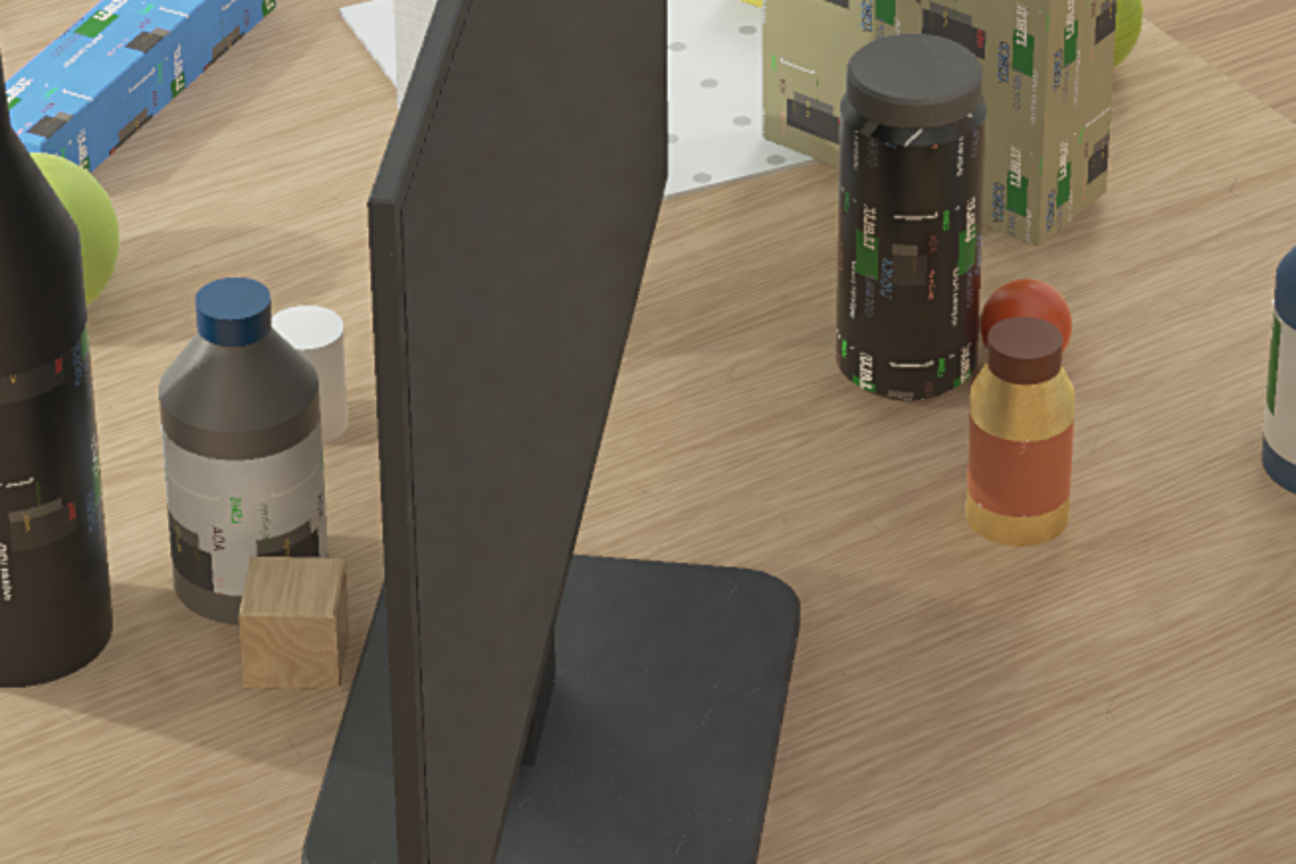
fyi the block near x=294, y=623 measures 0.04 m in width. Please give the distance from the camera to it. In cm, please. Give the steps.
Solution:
Actual size = 4.0 cm (given)
Edges: (240, 623), (347, 623)
Size in the image = 347 − 240 = 107 px
Focal length ≈ 4790 px
Distance from the camera = focal length × actual size ÷ size in the image = 4790 × 4.0 ÷ 107 = 179.1 cm
